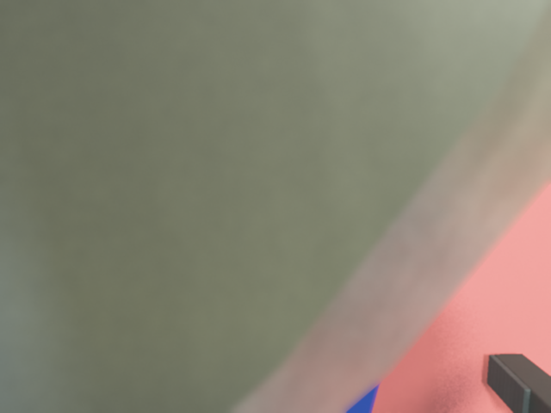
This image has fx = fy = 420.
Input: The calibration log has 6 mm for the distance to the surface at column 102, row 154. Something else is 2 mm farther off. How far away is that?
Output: 8 mm
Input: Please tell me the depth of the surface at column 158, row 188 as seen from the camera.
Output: Approx. 6 mm
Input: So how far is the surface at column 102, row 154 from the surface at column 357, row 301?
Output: Approx. 5 mm
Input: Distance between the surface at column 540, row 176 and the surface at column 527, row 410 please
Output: Approx. 113 mm
